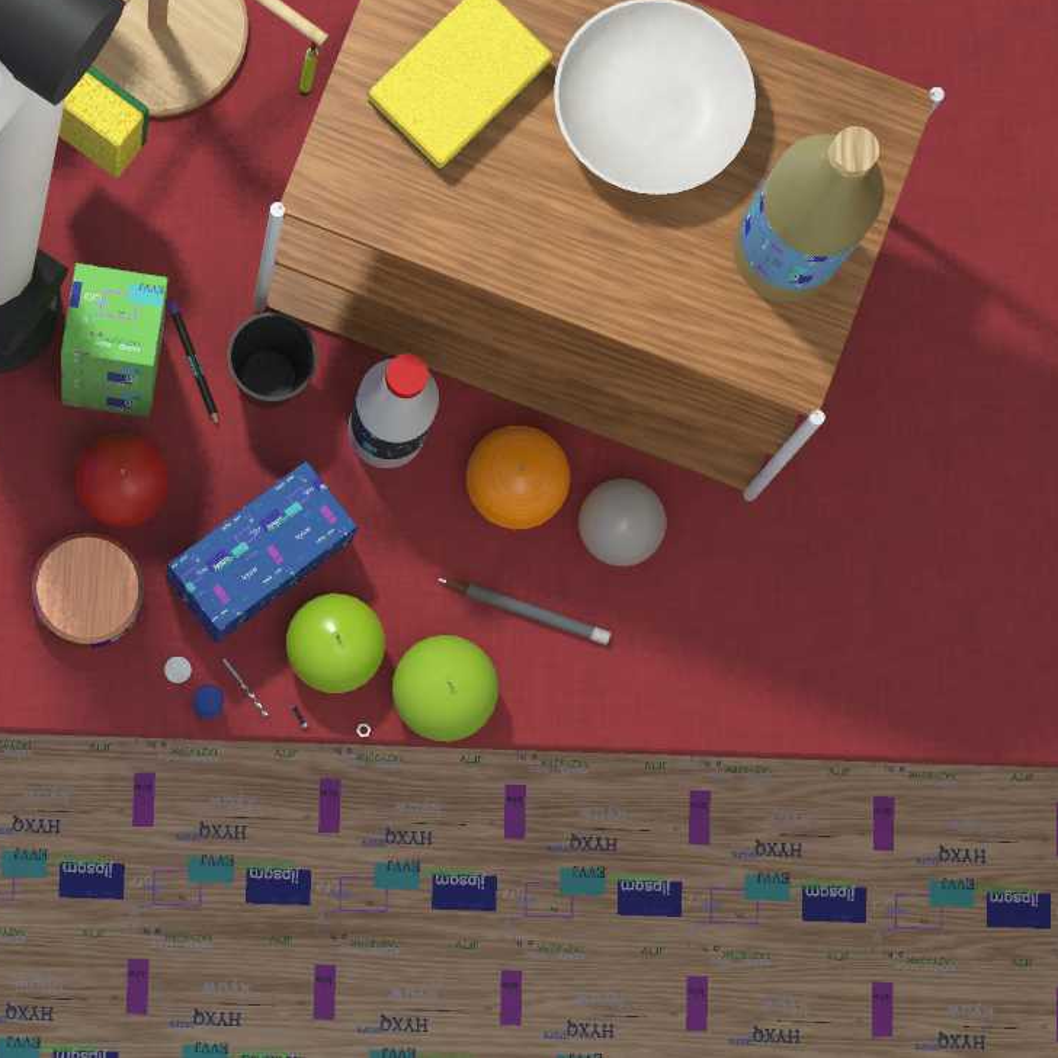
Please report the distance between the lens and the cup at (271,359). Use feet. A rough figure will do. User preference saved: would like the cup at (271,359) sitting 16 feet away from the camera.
12 feet.
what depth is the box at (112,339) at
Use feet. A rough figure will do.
11 feet.
